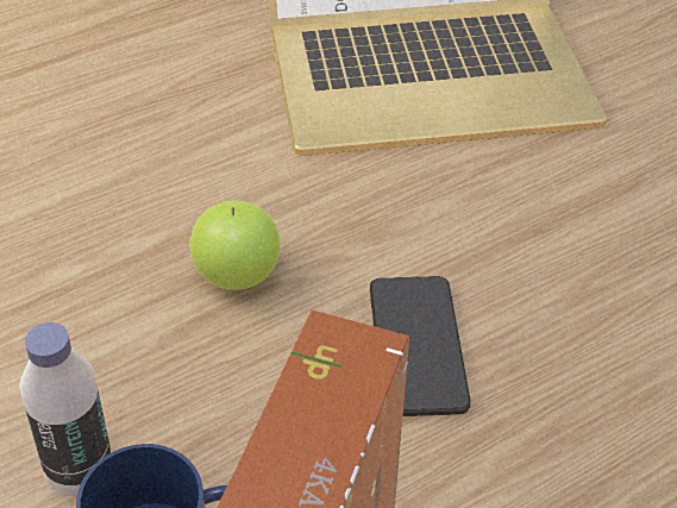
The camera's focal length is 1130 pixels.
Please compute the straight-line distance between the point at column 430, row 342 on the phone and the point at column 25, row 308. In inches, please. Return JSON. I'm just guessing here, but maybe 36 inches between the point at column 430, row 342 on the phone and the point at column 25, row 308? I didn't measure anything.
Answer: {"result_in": 14.2}
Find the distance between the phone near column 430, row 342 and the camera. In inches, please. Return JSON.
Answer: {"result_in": 38.3}
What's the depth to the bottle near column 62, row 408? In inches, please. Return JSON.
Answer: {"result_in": 31.3}
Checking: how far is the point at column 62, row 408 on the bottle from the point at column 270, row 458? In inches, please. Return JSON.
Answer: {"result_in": 11.8}
